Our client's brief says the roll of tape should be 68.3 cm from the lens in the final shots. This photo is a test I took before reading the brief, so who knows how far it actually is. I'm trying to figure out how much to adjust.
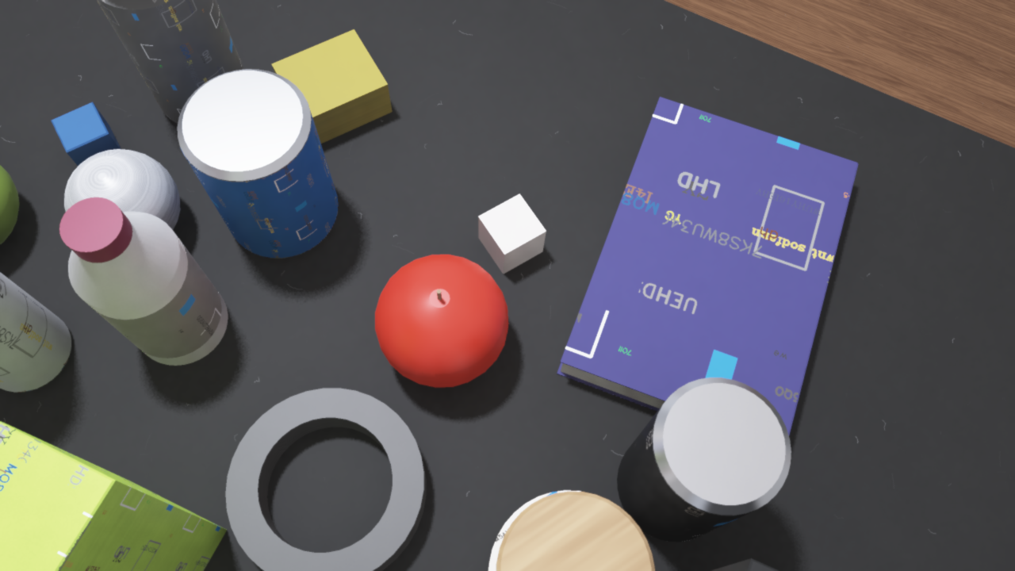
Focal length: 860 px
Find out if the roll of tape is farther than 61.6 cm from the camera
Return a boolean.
false

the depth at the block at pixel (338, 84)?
58 cm

